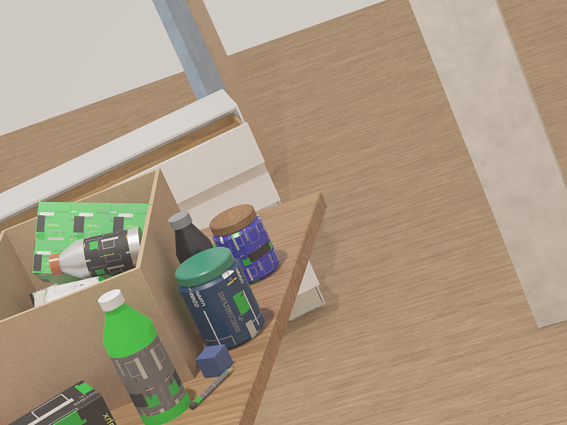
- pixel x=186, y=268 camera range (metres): 2.09
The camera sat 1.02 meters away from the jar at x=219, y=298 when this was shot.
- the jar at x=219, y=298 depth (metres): 1.02
